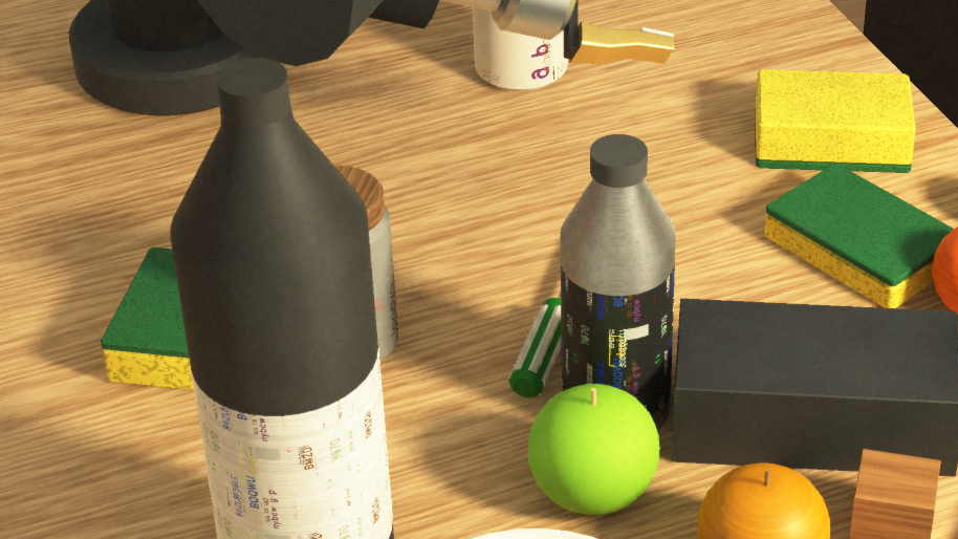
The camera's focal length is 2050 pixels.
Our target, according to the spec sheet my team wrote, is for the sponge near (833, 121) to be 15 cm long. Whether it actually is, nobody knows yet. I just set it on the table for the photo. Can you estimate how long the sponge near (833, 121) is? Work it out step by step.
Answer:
Distance from the camera ≈ 133.8 cm
Opposite edges: (754, 118), (914, 123)
Apparent span = √((914 − 754)² + (123 − 118)²) = 160 px
Real span = distance from the camera × apparent span / focal length = 133.8 × 160 / 2050 = 10.4 cm
